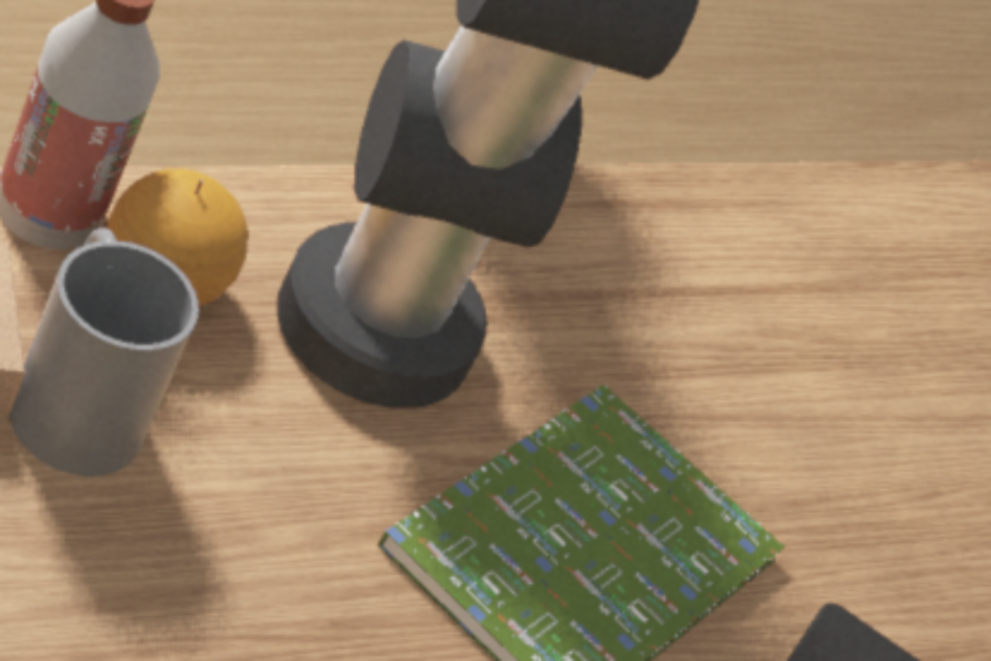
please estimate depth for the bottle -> 1.42 metres
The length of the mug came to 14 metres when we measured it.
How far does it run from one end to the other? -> 14 metres can't be right. It looks like about 0.12 metres.
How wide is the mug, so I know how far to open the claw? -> 0.07 metres
